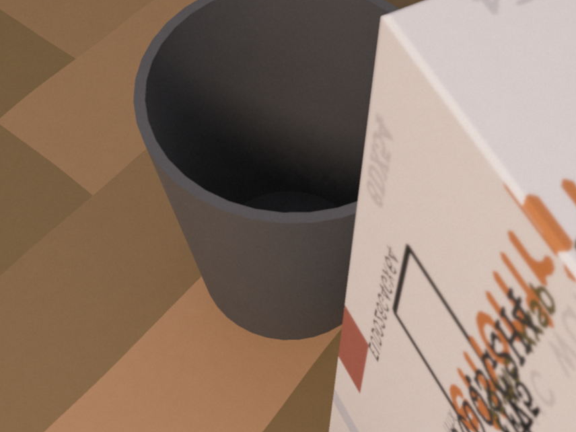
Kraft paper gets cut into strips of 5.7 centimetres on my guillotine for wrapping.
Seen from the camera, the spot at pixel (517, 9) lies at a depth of 13.7 centimetres.
